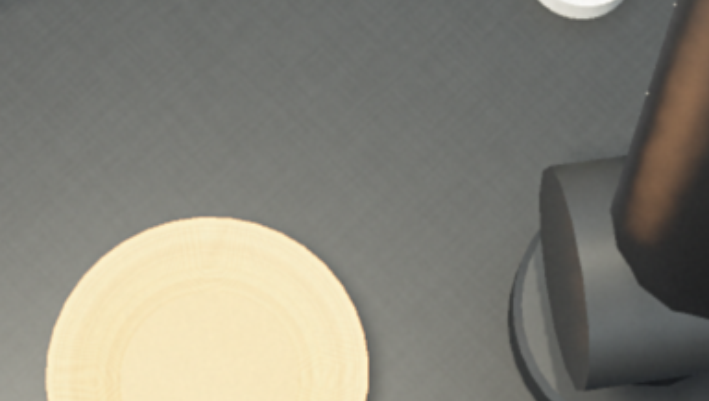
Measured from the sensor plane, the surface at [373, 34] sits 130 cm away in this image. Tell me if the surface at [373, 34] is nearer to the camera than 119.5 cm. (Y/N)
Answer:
N
